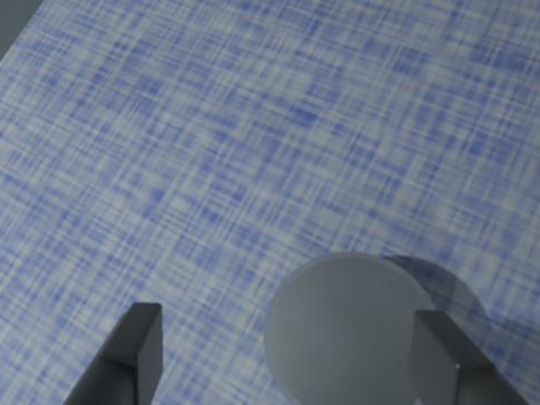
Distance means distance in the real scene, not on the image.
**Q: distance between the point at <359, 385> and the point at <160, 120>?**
roughly 206 millimeters

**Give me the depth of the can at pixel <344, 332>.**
roughly 241 millimeters

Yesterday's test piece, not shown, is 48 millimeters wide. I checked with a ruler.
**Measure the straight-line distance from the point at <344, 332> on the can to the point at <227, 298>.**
roughly 77 millimeters

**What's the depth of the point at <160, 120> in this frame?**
roughly 333 millimeters

